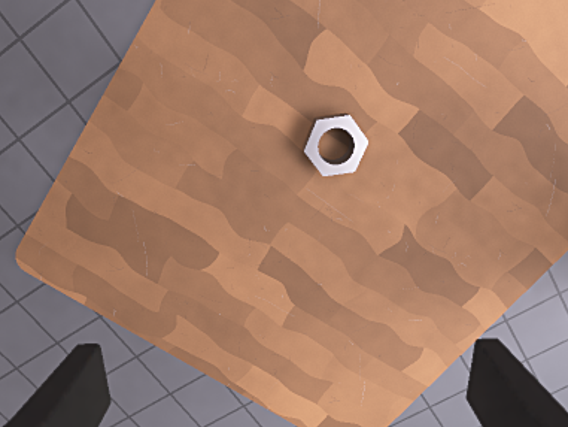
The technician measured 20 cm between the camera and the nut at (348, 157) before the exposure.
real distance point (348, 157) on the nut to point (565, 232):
12.7 cm
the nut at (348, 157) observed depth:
20 cm
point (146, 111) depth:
20.2 cm
